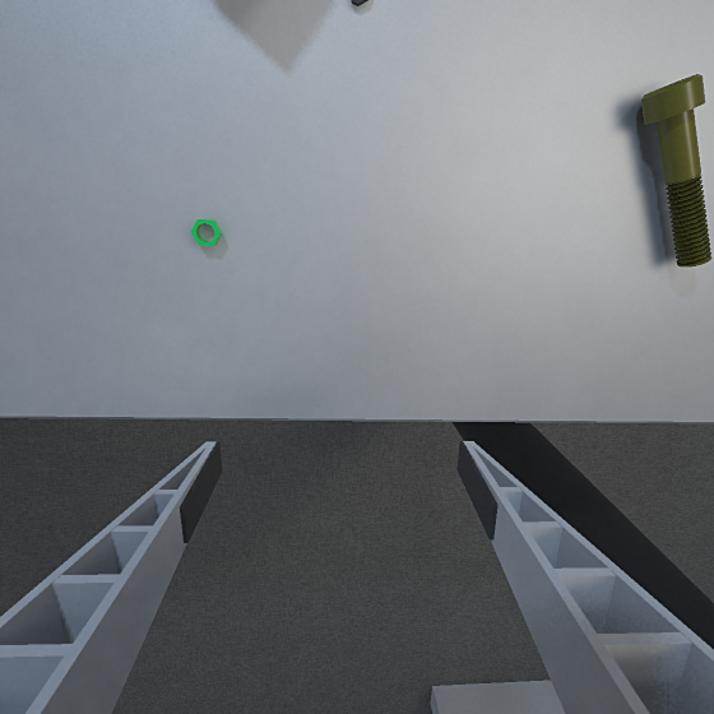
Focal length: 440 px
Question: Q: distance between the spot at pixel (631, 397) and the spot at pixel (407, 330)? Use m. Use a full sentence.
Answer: In the real scene, the spot at pixel (631, 397) and the spot at pixel (407, 330) are separated by 0.115 metres, point to point.

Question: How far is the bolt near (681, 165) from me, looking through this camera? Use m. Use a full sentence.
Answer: Seen from the camera, the bolt near (681, 165) lies at a depth of 0.167 metres.

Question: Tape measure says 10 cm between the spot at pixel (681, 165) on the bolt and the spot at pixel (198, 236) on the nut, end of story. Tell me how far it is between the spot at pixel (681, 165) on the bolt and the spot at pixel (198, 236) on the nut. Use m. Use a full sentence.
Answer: The distance from the spot at pixel (681, 165) on the bolt to the spot at pixel (198, 236) on the nut is 0.1 metres.

